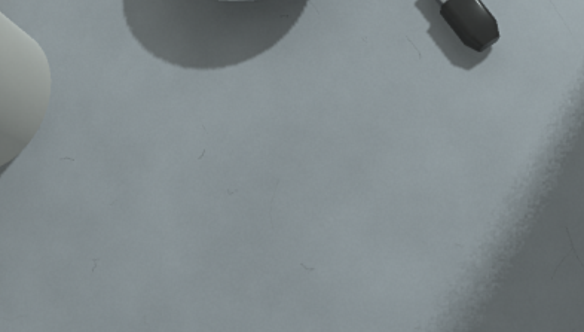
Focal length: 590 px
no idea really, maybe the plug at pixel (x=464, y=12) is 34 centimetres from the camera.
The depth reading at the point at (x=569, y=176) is 21.1 centimetres.
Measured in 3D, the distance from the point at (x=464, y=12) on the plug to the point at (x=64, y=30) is 17.2 centimetres.
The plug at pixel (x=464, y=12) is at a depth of 21.9 centimetres.
